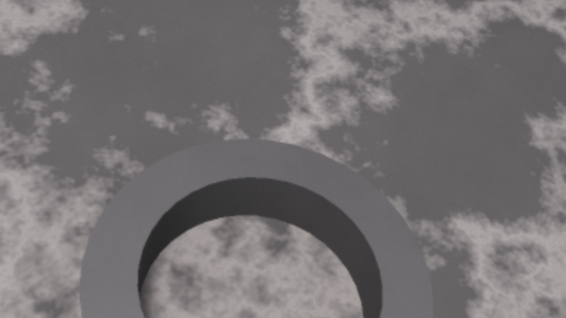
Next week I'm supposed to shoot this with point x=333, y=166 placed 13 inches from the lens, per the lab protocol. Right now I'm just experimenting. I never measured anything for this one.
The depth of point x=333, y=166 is 10 inches.
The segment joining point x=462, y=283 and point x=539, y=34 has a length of 6.1 inches.
